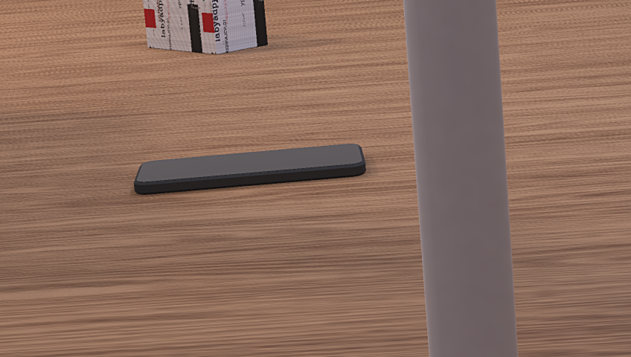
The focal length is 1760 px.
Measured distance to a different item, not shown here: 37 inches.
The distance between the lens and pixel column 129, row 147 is 49.3 inches.
